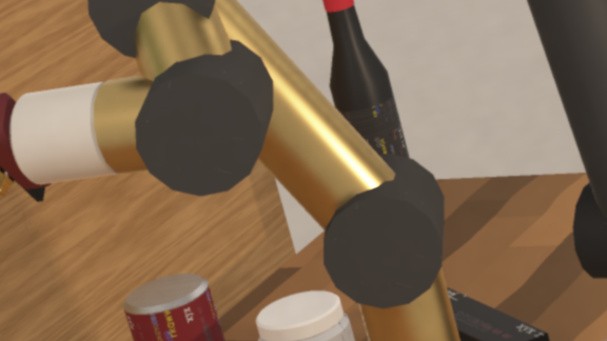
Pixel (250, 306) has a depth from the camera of 2.13m.
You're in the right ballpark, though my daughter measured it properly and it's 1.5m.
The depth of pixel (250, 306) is 1.5m.
